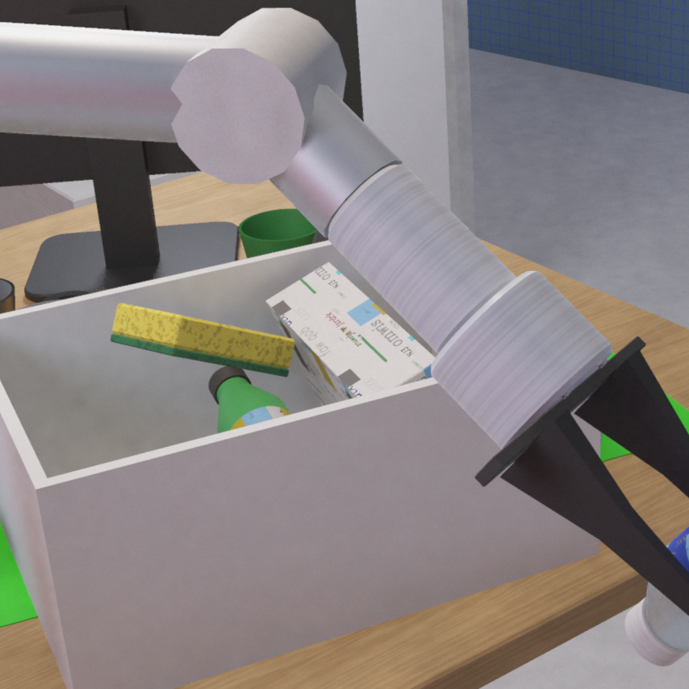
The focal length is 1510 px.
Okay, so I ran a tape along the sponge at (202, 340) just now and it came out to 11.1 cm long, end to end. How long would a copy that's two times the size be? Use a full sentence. That comes to 22.2 cm.
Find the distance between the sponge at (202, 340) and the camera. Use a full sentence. The range from the camera to the sponge at (202, 340) is 89 cm.
